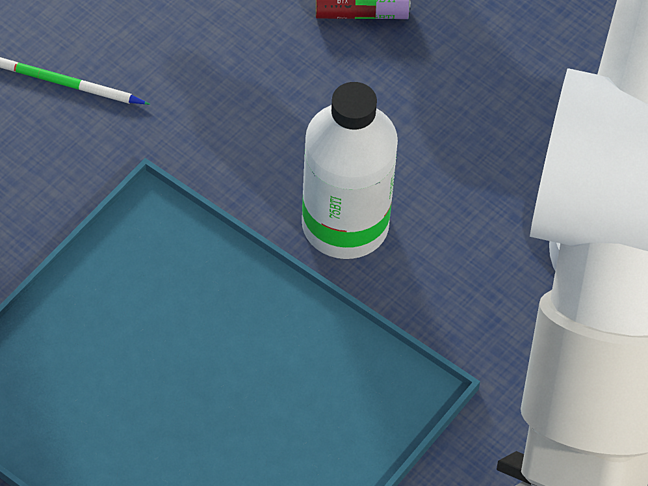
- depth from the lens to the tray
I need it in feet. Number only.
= 5.5
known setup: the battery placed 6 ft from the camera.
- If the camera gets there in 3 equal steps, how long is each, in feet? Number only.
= 2
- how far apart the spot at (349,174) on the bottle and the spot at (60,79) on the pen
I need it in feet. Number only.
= 0.9
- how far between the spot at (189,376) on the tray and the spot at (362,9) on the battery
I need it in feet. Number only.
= 1.1
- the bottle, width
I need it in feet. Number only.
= 0.2
